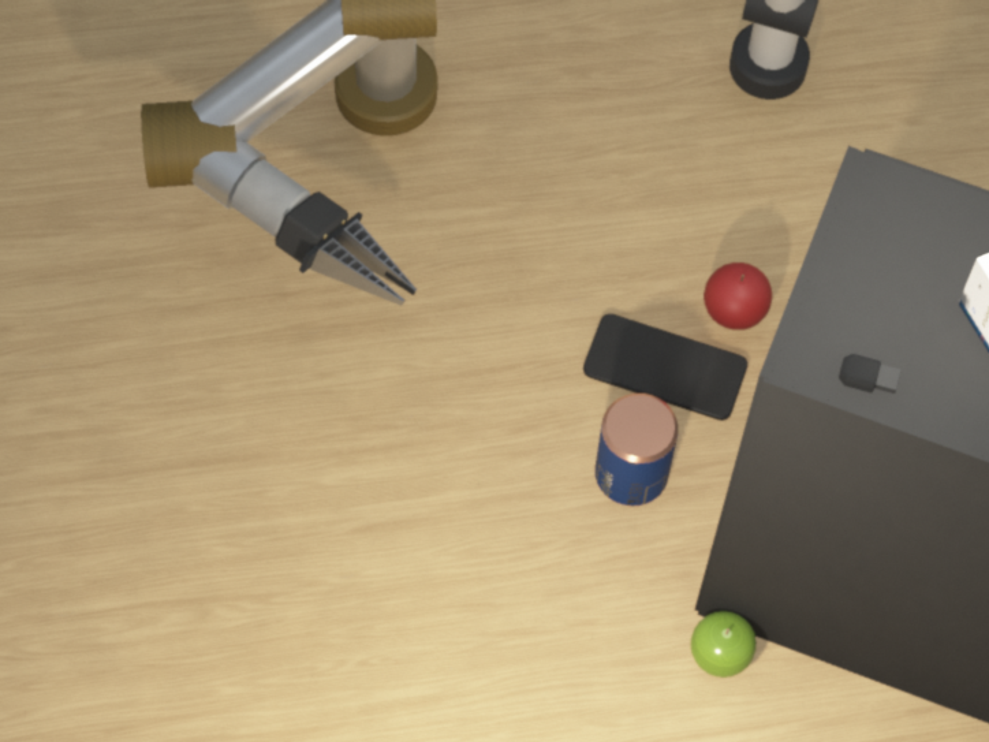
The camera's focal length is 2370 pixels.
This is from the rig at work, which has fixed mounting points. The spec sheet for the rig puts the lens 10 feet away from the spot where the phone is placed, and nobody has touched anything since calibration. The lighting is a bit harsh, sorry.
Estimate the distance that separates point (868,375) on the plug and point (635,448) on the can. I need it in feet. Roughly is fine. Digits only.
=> 2
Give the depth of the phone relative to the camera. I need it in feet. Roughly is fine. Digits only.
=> 10
